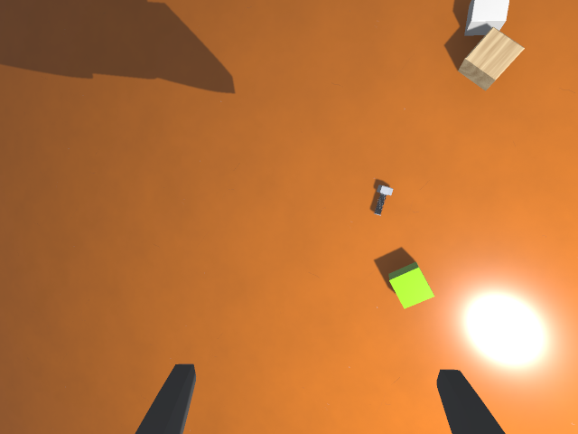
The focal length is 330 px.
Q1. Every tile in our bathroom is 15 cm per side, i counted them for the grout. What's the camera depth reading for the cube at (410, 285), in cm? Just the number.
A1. 37.8

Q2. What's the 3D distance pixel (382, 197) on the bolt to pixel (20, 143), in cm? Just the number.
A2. 61.9

